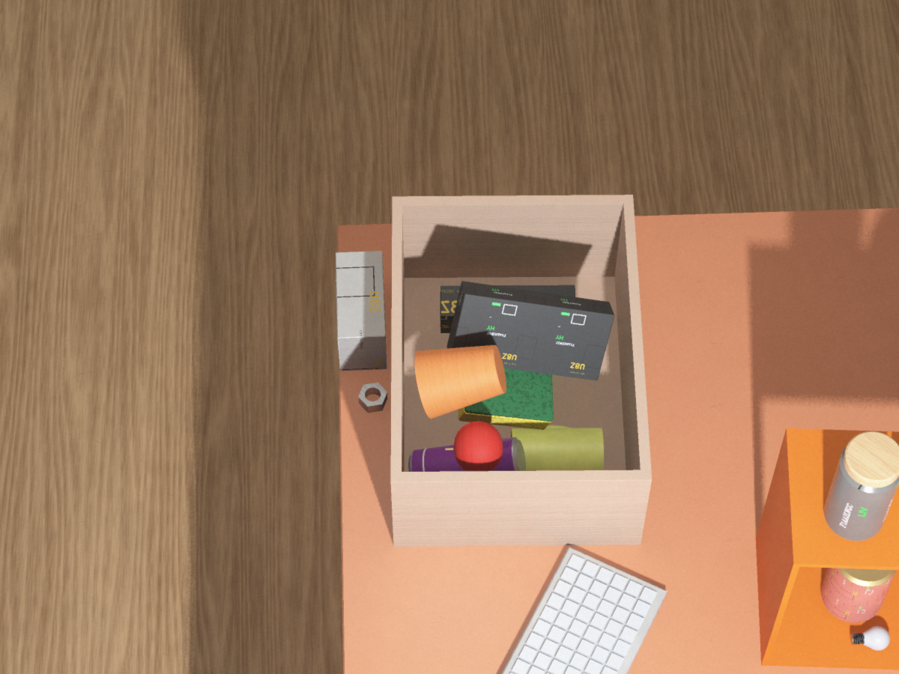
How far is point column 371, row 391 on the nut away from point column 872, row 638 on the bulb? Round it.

Close to 2 ft.

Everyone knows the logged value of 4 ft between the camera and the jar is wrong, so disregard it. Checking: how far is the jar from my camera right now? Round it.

7 ft from the camera.

